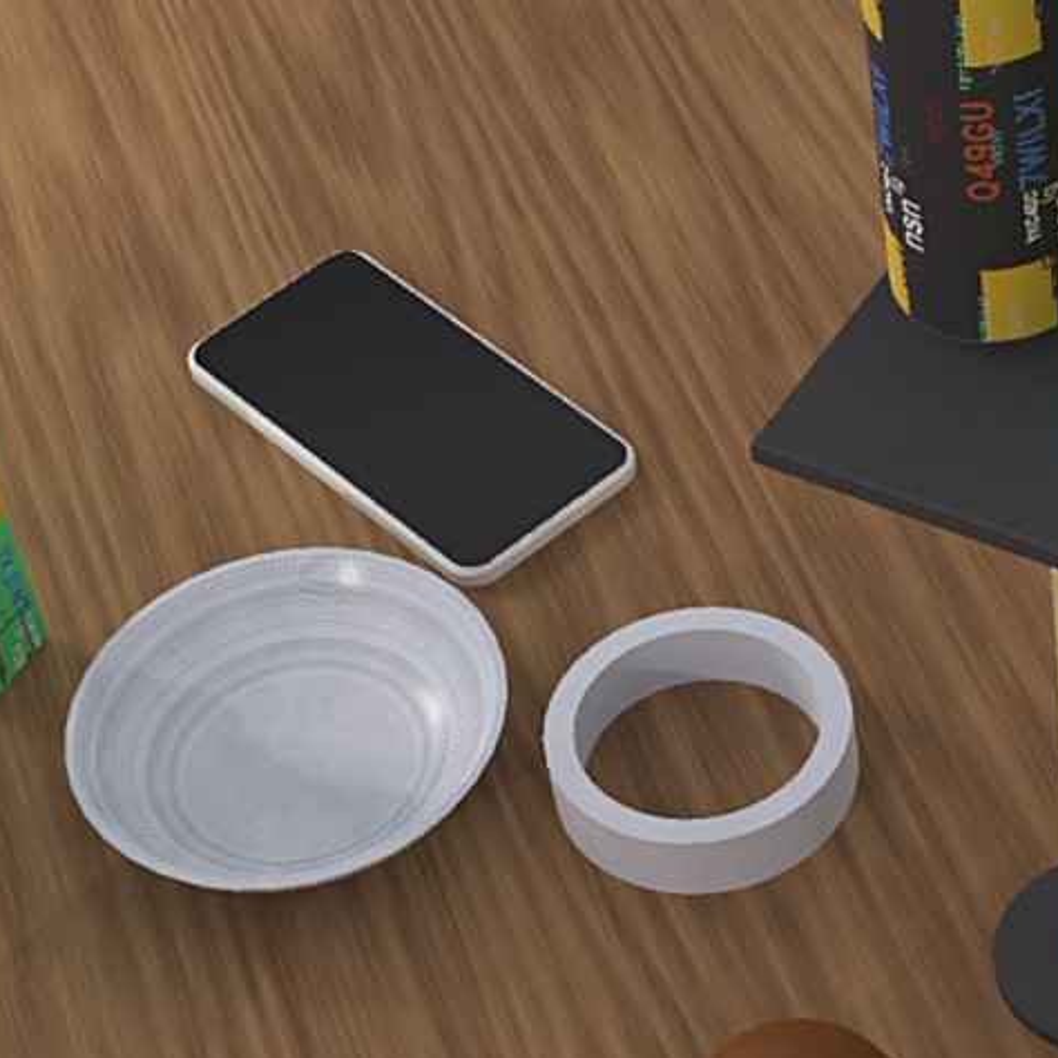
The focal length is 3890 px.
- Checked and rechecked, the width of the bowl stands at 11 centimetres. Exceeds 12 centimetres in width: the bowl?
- no
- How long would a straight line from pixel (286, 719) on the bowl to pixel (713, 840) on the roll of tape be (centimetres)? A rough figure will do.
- 13 centimetres
